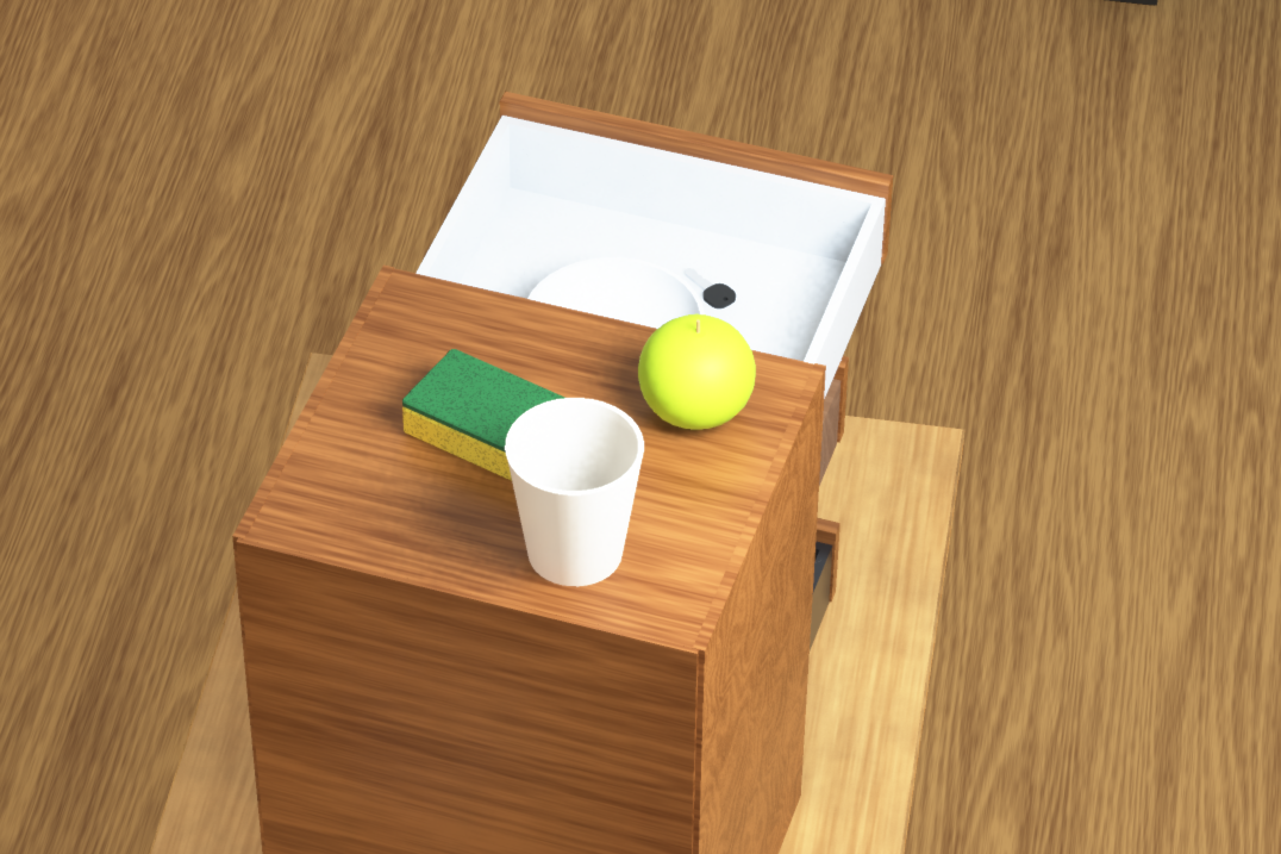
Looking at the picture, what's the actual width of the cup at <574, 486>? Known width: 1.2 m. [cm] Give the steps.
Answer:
1.2 m can't be right, so I'll go by the picture.
Depth ≈ 249.9 cm
Endpoints: (513, 479), (632, 503)
Size in pixels = sqrt((632 - 513)^2 + (503 - 479)^2) = 121 px
Focal length ≈ 3900 px
Physical size = depth * size in pixels / focal length = 249.9 * 121 / 3900 = 7.8 cm
